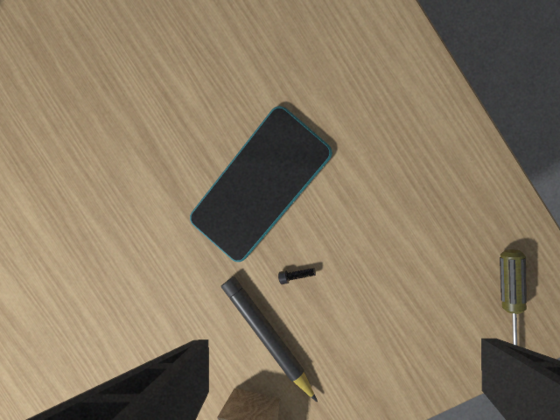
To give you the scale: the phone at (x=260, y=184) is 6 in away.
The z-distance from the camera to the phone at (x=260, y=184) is 6 in.
